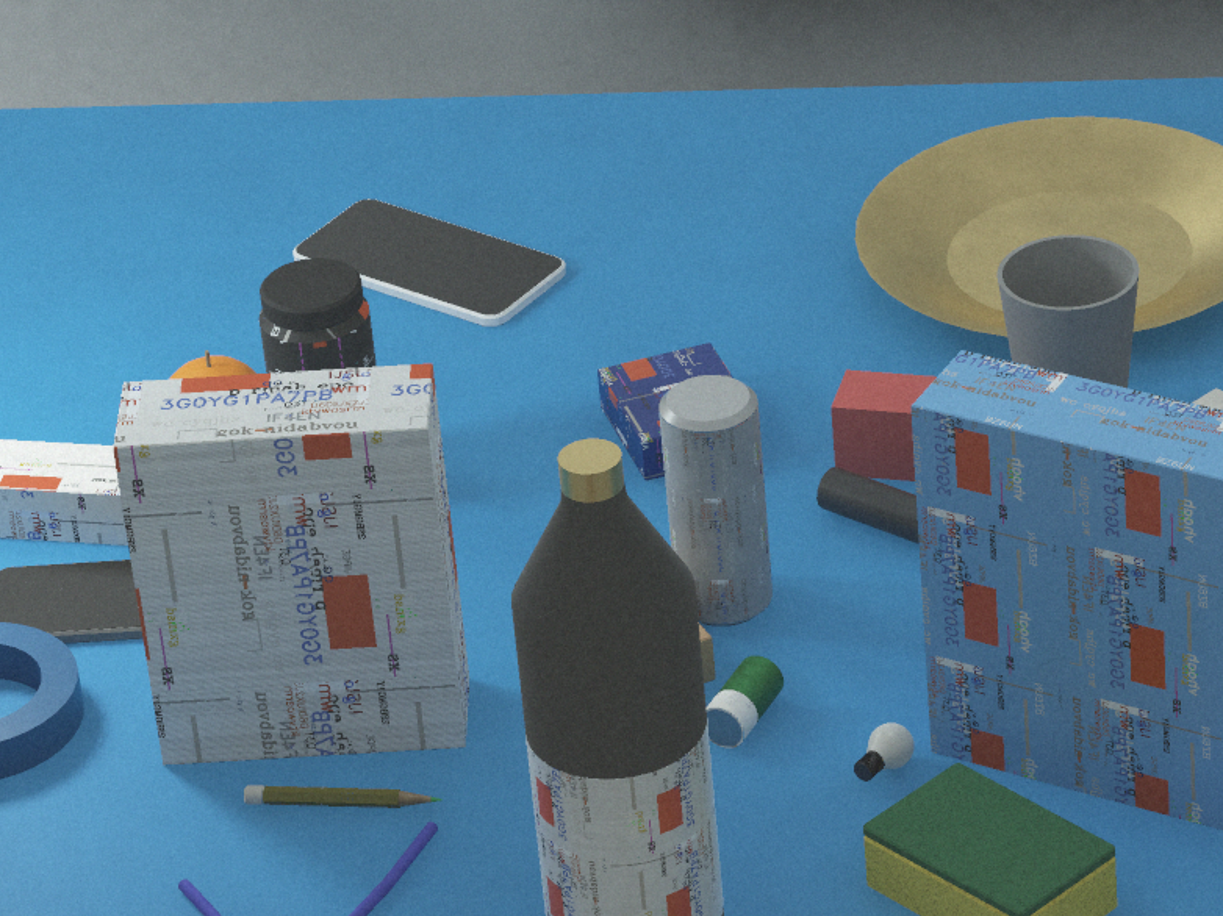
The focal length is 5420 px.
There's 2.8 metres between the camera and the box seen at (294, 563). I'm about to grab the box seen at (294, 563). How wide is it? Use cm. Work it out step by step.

Depth ≈ 280.0 cm (given)
Endpoints: (133, 574), (455, 554)
Apparent span = √((455 − 133)² + (574 − 554)²) = 323 px
True span = depth × apparent span / focal length = 280.0 × 323 / 5420 = 16.7 cm
